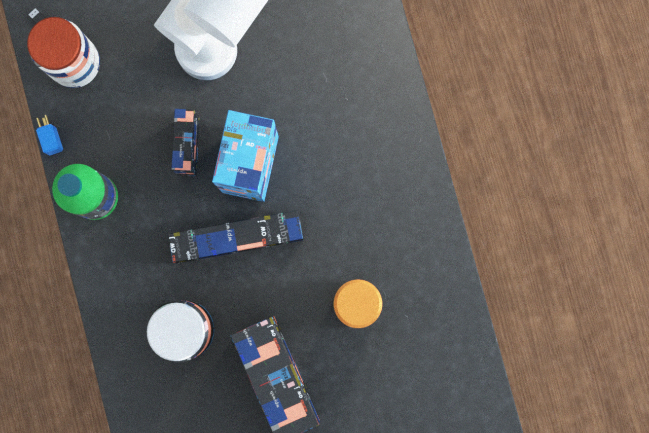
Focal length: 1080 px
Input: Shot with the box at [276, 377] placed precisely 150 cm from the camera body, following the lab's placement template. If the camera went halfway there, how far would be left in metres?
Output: It works out to 0.75m.
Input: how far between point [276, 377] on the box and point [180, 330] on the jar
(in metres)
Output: 0.15m
